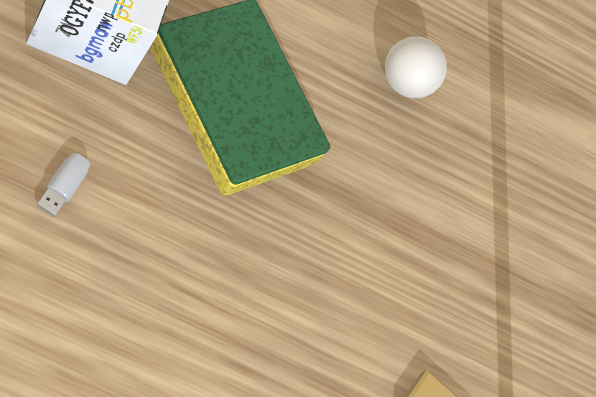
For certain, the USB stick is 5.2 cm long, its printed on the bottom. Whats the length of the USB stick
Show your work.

Physical size = 5.2 cm (as stated)
There's nothing to calculate: the length is 5.2 cm.
